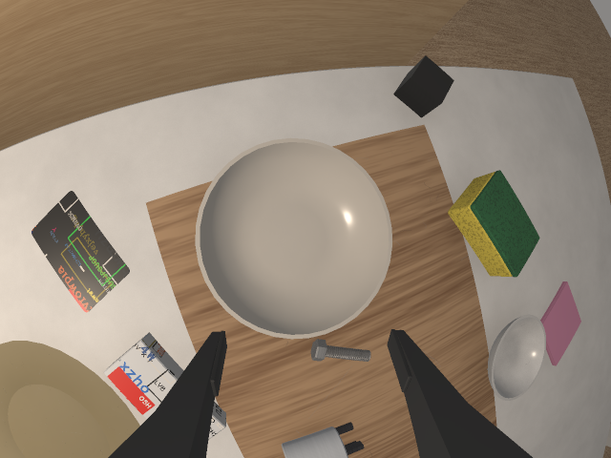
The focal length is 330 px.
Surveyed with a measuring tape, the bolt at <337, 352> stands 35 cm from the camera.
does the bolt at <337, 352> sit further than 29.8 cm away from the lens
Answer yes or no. yes
